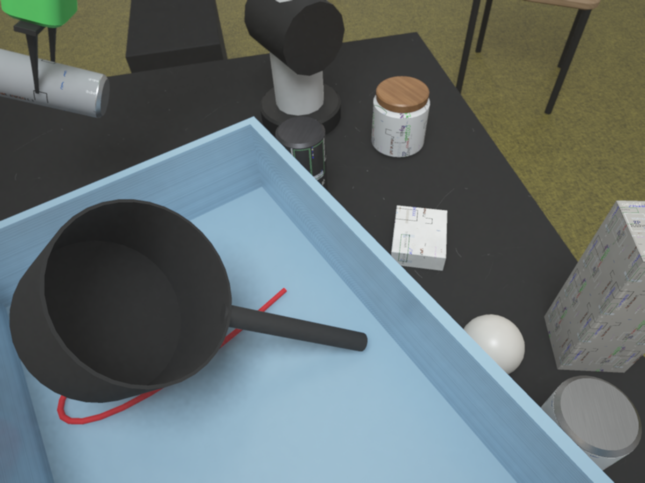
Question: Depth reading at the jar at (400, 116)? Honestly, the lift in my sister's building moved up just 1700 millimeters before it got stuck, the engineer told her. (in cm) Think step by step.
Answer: Actual span ~ 12.1 cm
Edge pixels: (396, 156), (404, 76)
Span in pixels = sqrt((404 - 396)**2 + (156 - 76)**2) = 80 px
Focal length ~ 480 px
Distance = focal length * actual span / span in pixels = 480 * 12.1 / 80 = 72.6 cm
